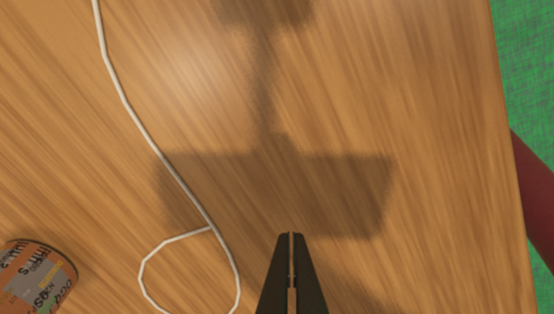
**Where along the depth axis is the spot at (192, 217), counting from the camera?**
0.295 metres.

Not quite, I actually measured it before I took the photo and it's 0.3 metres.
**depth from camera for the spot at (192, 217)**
0.3 metres.

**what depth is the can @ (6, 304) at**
0.285 metres.

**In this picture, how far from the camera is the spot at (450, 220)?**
0.273 metres.

